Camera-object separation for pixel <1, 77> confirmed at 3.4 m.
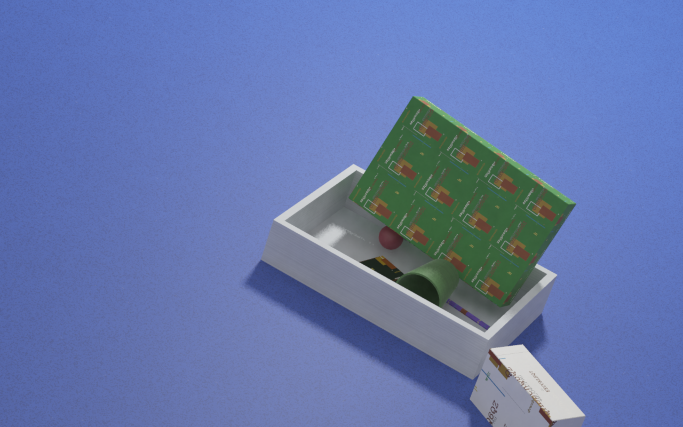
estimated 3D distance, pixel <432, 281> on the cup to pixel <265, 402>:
0.4 m
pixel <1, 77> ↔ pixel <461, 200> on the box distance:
0.8 m
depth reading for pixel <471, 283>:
3.2 m
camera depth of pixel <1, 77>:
3.4 m
